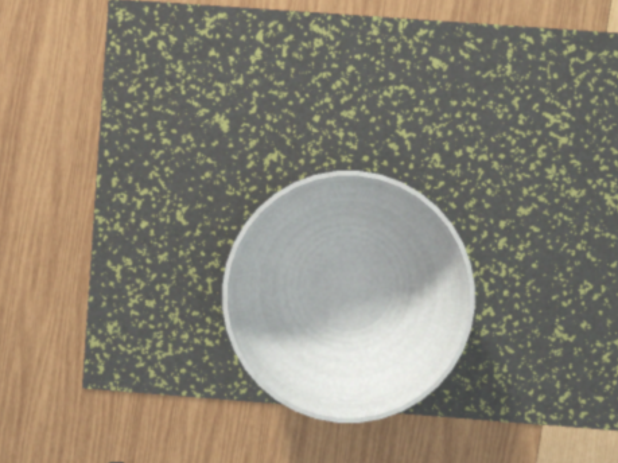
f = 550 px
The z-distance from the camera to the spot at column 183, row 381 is 42 cm.
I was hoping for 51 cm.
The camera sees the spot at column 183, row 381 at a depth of 42 cm.
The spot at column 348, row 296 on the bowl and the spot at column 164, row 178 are 16 cm apart.
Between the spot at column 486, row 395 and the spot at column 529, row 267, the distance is 10 cm.
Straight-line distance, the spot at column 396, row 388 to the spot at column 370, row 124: 19 cm.
